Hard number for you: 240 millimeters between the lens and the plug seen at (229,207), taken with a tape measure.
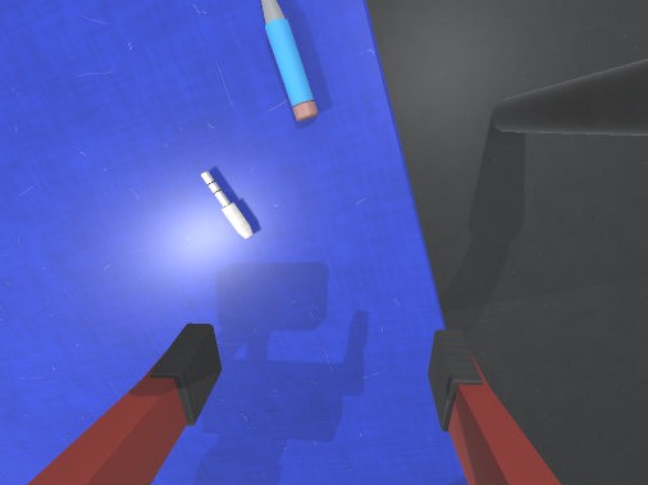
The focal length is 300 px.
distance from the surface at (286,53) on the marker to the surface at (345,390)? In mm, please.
Approx. 280 millimeters
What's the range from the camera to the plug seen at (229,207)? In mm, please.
240 millimeters
